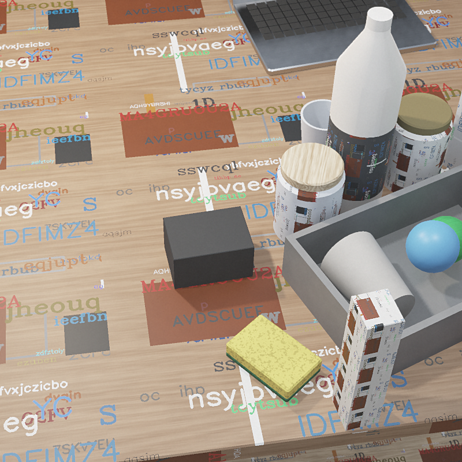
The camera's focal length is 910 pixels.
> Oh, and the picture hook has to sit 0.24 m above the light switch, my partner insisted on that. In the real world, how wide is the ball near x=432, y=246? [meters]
0.064 m
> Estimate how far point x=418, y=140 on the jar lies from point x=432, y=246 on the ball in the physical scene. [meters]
0.178 m
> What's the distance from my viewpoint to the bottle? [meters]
1.128 m
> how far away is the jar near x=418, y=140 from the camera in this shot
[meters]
1.223 m
